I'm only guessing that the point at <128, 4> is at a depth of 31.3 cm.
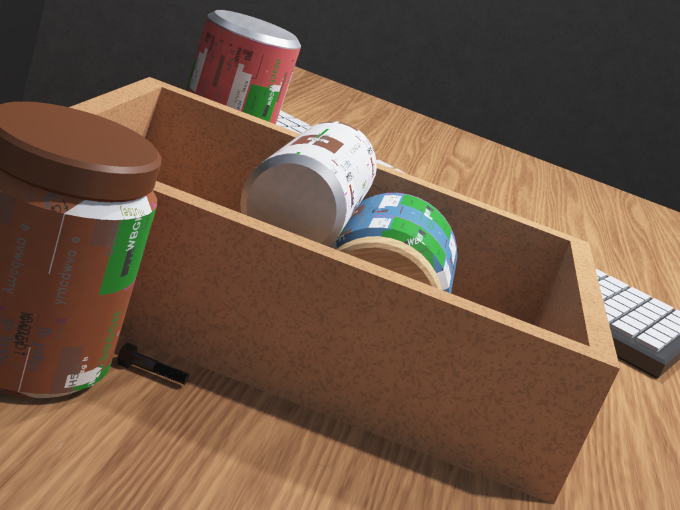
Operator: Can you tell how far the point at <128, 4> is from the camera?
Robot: 366.9 cm
